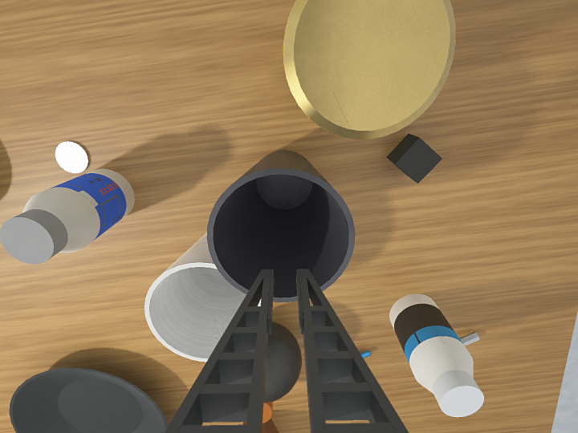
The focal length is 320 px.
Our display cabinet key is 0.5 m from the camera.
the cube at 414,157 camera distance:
0.234 m
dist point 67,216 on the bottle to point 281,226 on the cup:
0.138 m
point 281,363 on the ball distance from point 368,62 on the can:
0.229 m
